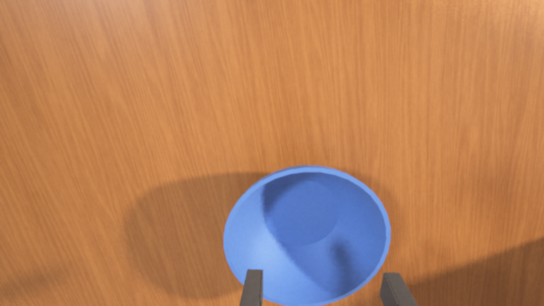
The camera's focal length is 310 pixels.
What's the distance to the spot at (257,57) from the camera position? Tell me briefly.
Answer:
Estimated at 8 inches.
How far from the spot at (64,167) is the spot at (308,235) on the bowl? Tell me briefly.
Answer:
approx 7.7 inches
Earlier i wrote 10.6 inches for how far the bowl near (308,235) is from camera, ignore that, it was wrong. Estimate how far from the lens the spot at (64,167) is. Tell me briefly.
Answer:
Around 9.1 inches.
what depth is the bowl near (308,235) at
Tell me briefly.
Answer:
Around 9.9 inches.
